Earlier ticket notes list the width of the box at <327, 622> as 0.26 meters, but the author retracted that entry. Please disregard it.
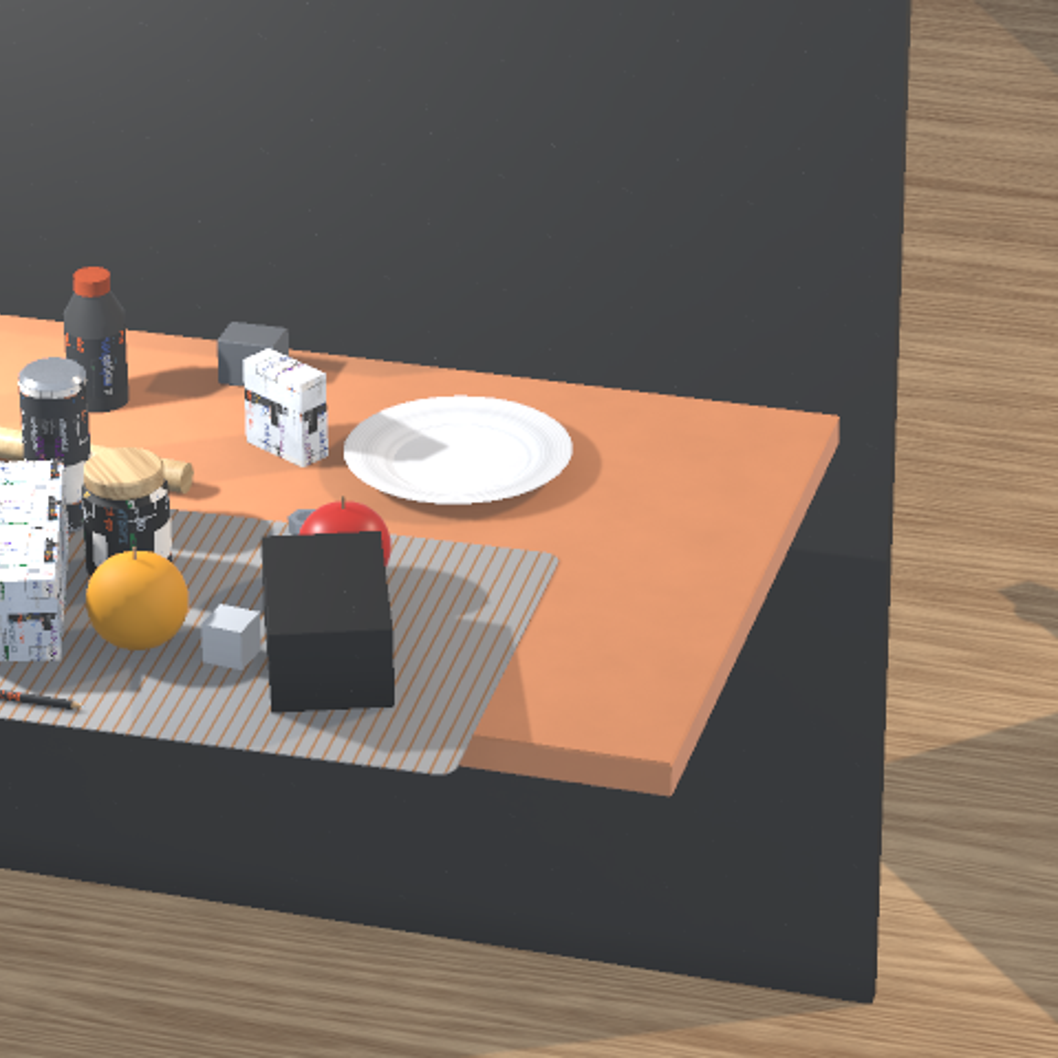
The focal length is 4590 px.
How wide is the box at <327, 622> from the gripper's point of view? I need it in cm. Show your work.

Distance from the camera ≈ 336.5 cm
Edge pixels: (264, 625), (390, 618)
Size in pixels = √((390 − 264)² + (625 − 618)²) = 126 px
True size = distance from the camera × size in pixels / focal length = 336.5 × 126 / 4590 = 9.2 cm
